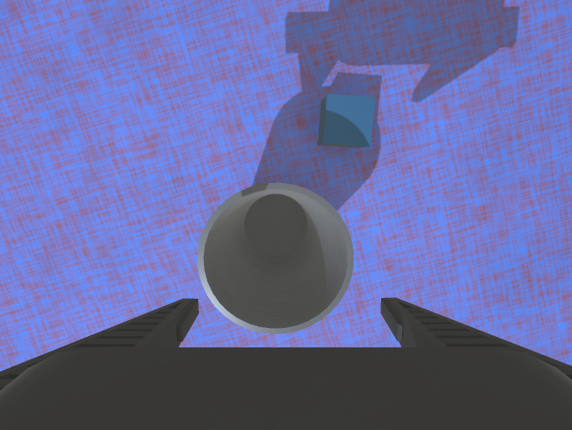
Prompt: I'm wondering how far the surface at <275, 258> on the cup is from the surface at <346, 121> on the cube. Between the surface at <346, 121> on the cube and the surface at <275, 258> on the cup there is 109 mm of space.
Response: 109 mm.

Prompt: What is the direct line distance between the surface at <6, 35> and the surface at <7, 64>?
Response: Approximately 19 mm.

